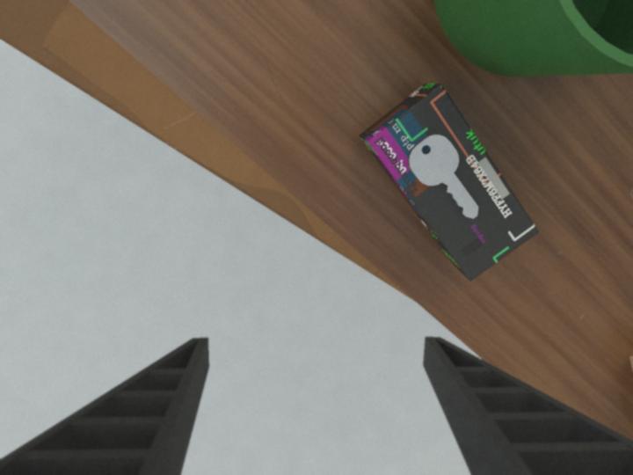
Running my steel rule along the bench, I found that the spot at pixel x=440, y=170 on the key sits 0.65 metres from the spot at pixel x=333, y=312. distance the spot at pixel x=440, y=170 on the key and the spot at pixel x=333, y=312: 0.65 metres
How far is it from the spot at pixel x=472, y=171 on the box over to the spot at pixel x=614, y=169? 0.08 metres
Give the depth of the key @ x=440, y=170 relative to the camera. 0.2 metres
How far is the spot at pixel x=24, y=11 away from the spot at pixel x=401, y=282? 0.19 metres
